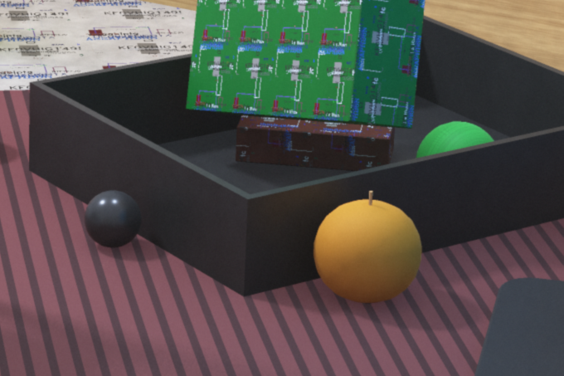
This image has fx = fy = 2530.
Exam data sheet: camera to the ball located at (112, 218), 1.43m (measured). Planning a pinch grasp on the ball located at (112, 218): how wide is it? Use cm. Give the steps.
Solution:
Distance from the camera = 143.0 cm (from the question)
Endpoints: (92, 239), (132, 199)
Span in pixels = √((132 − 92)² + (239 − 199)²) = 57 px
Real span = distance from the camera × span in pixels / focal length = 143.0 × 57 / 2530 = 3.2 cm
